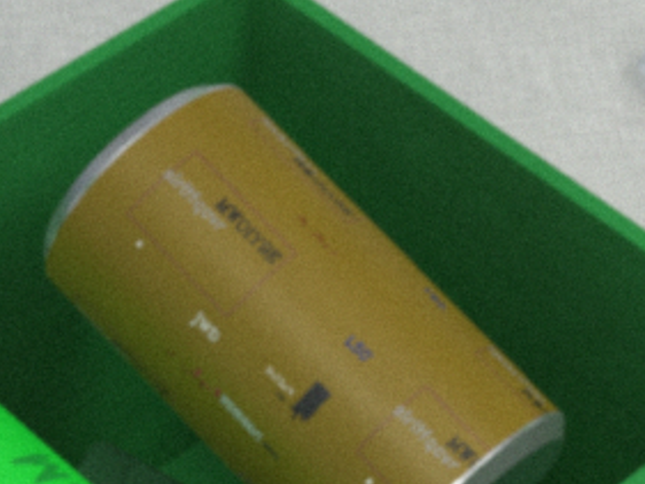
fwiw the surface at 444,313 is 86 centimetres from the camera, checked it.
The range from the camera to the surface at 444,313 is 86 centimetres.
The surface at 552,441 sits 85 centimetres from the camera.
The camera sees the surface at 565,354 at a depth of 94 centimetres.
